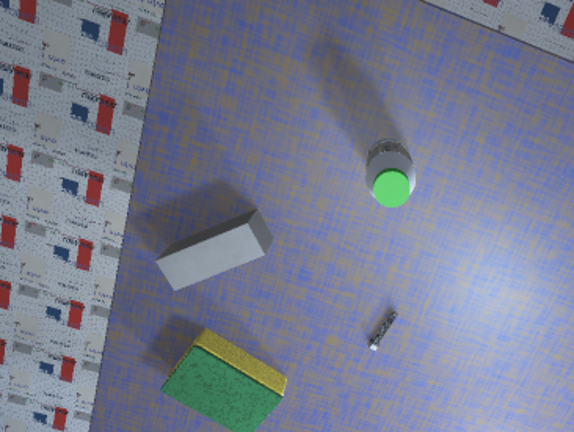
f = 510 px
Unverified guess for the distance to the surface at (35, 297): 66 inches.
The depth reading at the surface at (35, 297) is 56.6 inches.
